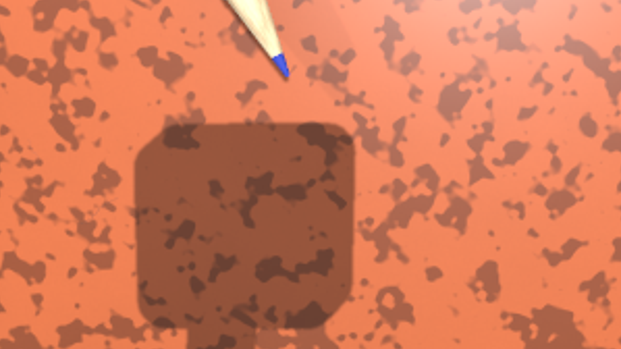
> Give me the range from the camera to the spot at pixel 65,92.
0.131 m.
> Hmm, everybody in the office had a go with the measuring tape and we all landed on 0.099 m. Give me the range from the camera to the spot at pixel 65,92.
0.099 m.
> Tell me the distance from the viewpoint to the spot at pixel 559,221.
0.094 m.
